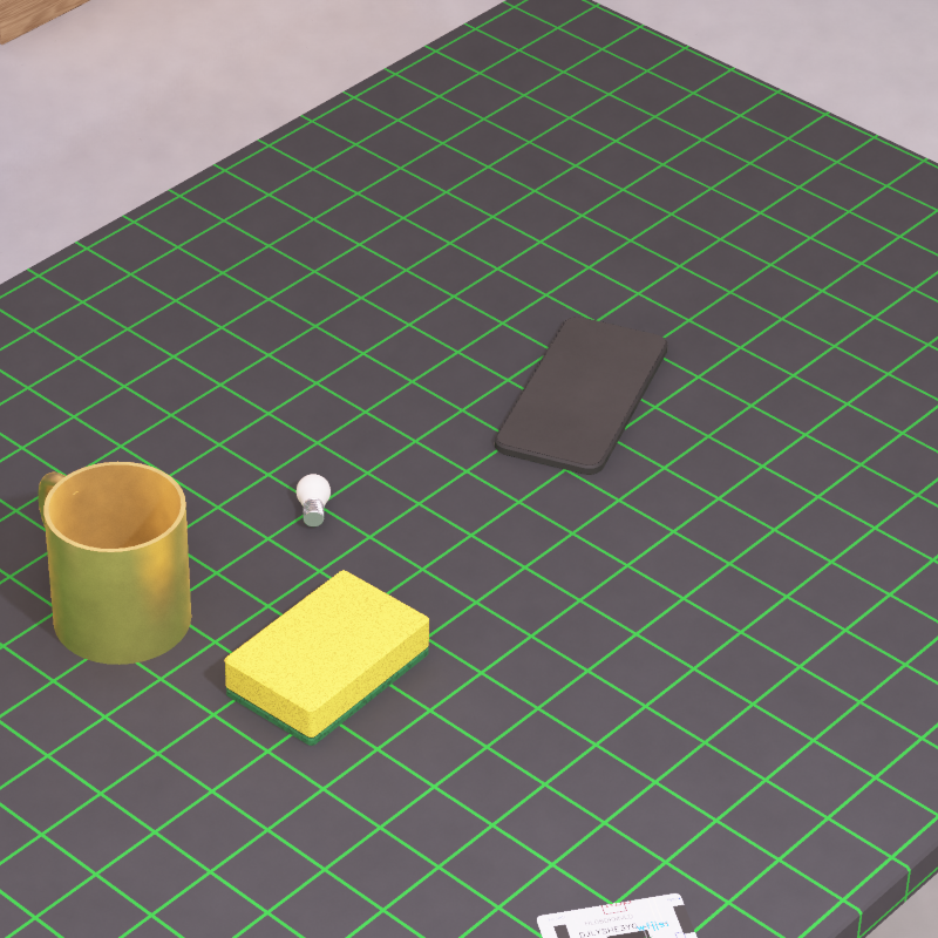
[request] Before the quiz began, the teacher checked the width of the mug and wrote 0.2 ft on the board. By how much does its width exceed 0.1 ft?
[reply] 0.1 ft
